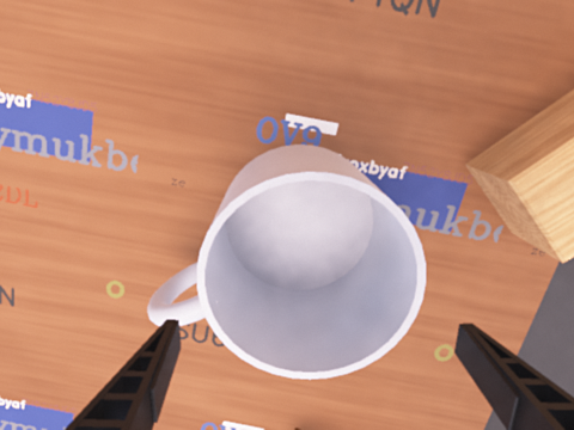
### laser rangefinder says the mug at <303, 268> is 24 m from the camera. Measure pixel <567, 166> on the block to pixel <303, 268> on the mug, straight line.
13.1 cm

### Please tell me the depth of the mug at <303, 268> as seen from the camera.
24 m can't be right. It looks like about 23.7 cm.

